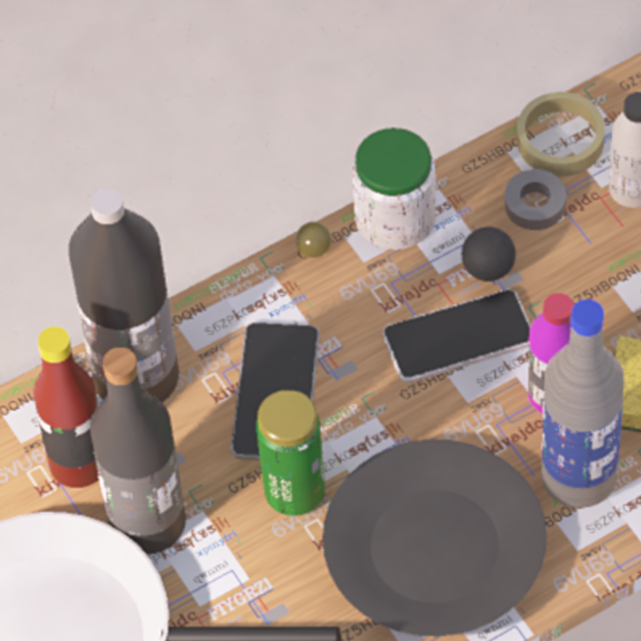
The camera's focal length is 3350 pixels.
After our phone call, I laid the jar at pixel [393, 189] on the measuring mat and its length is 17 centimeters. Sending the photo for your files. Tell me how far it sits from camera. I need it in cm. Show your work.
True span = 17.0 cm (your figure)
Opposite edges: (394, 128), (394, 248)
Span in the image = 248 - 128 = 120 px
Distance = focal length * true span / span in the image = 3350 * 17.0 / 120 = 474.6 cm
